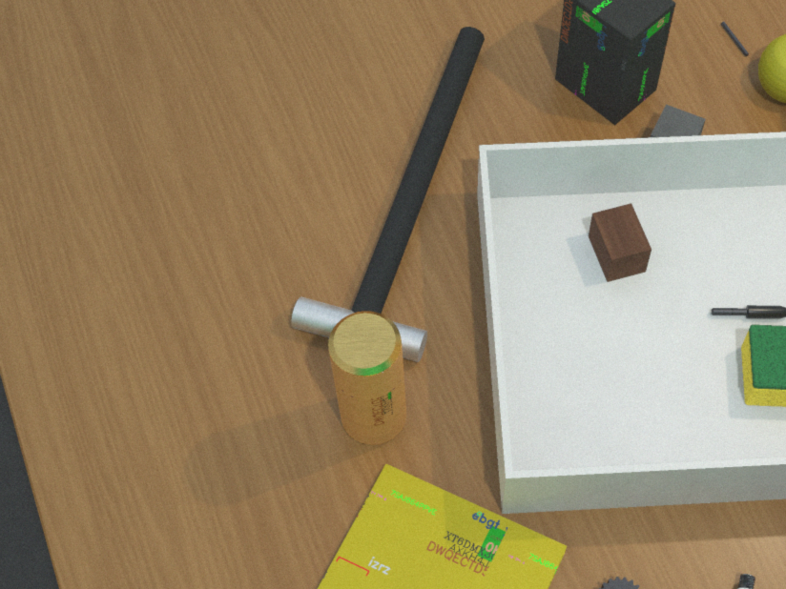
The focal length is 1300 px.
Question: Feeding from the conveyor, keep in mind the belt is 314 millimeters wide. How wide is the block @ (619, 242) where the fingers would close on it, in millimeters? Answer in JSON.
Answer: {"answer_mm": 46}

